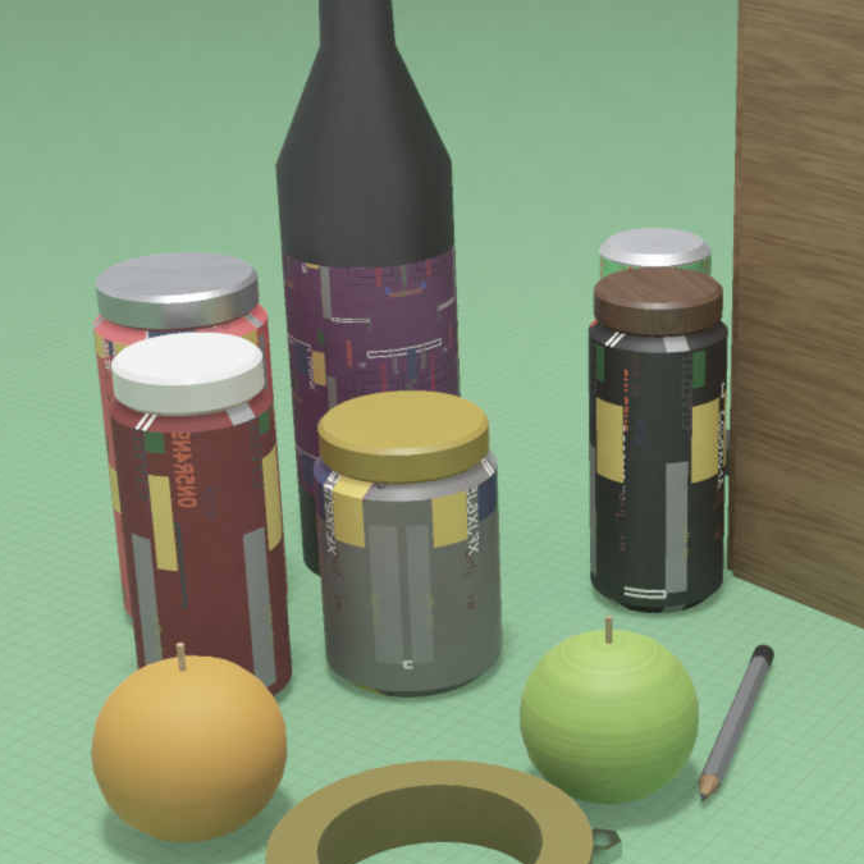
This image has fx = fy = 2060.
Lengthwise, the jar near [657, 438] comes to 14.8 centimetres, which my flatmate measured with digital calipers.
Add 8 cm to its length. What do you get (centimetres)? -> 22.8 cm
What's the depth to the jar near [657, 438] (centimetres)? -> roughly 85.7 cm
